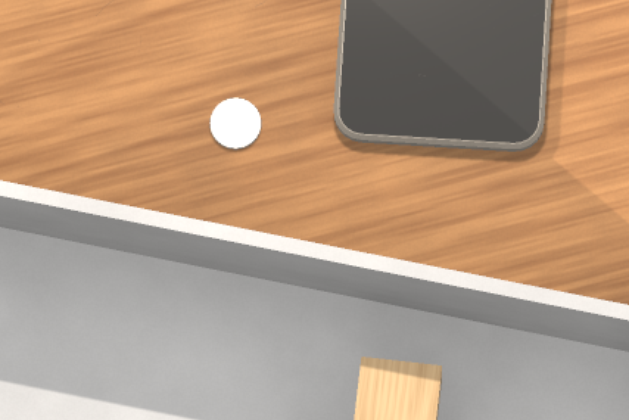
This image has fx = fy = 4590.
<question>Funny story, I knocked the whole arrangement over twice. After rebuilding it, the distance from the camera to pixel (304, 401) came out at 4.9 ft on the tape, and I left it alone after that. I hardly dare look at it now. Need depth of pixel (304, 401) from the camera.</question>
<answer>4.9 ft</answer>
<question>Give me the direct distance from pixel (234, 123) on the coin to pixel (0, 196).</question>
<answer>0.3 ft</answer>
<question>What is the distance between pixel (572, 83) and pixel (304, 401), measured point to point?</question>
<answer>0.5 ft</answer>
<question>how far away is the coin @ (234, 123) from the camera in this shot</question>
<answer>5 ft</answer>
